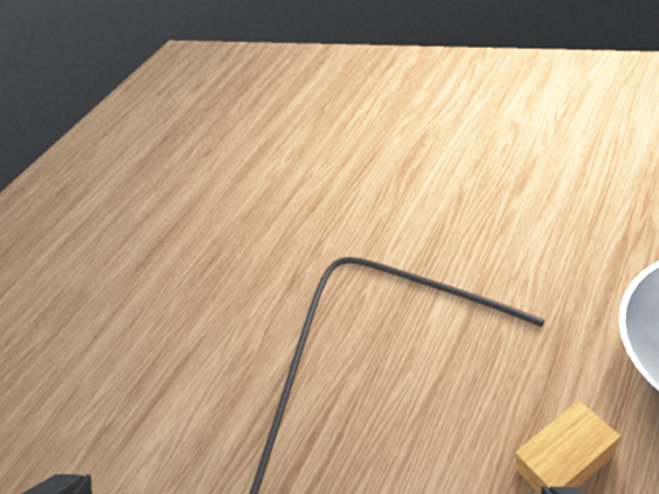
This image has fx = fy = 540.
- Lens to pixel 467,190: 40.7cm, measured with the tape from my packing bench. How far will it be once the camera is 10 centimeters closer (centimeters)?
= 30.7
